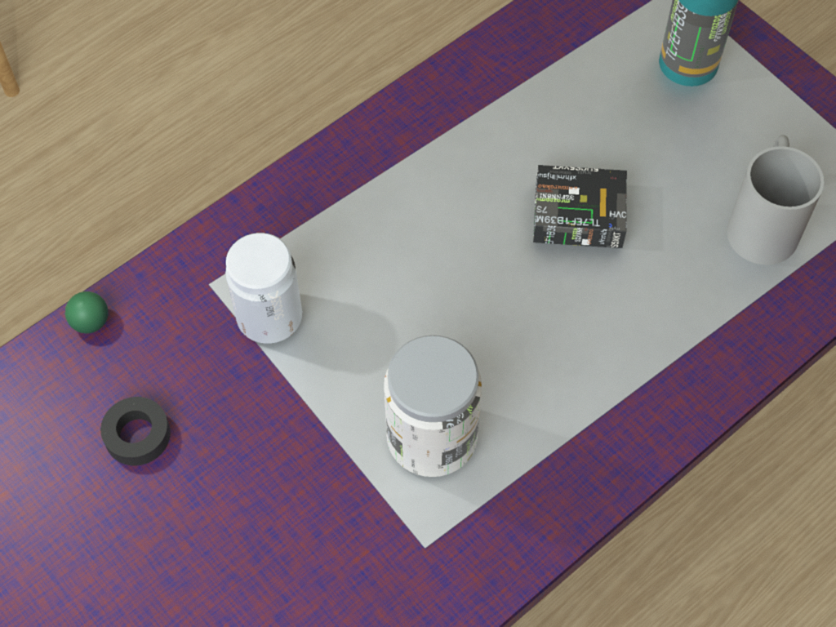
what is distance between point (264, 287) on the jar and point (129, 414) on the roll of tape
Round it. Close to 18 cm.
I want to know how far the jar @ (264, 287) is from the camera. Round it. Approximately 122 cm.
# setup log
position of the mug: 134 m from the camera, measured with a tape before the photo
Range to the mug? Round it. I think there's been a mix-up: it looks like 134 cm, not 134 m.
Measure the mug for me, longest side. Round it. I'd say 12 cm.
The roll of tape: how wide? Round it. Close to 6 cm.
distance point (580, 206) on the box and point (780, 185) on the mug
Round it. Estimated: 19 cm.
